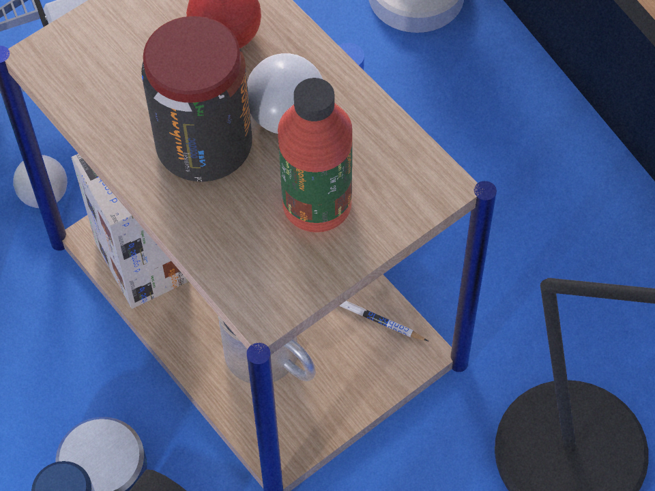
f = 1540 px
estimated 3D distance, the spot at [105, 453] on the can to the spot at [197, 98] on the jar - 450 mm
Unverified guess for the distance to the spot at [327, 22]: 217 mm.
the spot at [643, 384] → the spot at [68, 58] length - 652 mm
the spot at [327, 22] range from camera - 1770 mm
